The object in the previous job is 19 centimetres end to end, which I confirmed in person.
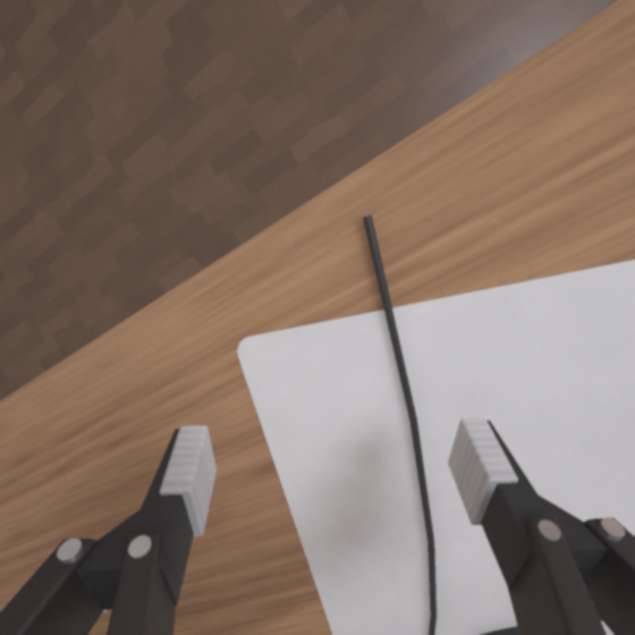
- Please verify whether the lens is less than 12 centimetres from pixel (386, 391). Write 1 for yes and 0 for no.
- 0
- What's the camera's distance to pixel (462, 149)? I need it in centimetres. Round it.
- 14 centimetres
